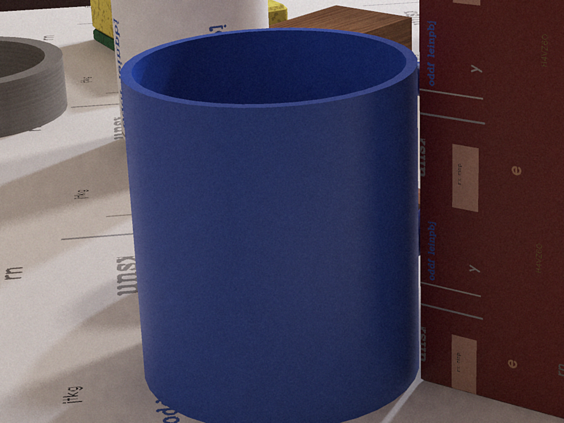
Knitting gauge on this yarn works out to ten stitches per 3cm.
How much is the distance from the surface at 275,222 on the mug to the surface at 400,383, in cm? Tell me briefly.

Around 6.6cm, point to point.

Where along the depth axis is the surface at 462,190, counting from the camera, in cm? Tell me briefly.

It's roughly 37.4cm from the lens.

